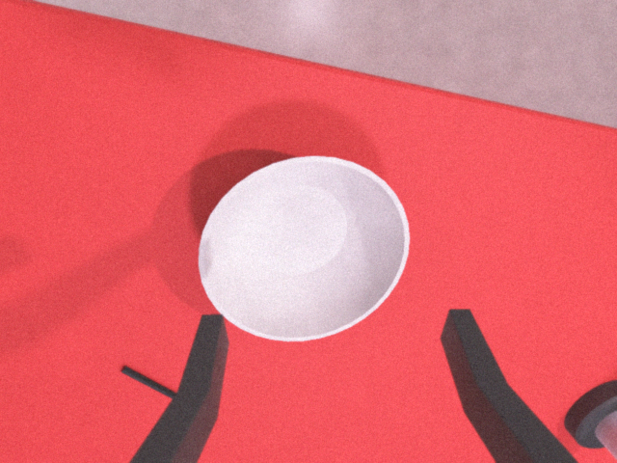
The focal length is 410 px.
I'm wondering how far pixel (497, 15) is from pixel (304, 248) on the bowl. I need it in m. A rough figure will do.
1.2 metres.

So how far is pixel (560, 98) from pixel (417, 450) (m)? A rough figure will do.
1.3 metres.

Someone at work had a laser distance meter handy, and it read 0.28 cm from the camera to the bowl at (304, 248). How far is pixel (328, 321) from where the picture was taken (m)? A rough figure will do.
0.28 metres.

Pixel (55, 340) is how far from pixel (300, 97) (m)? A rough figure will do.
0.23 metres.

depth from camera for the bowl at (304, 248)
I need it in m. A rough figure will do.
That 0.28 cm doesn't fit this picture. I'd estimate 0.28 metres.

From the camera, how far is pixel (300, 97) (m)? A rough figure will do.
0.24 metres.

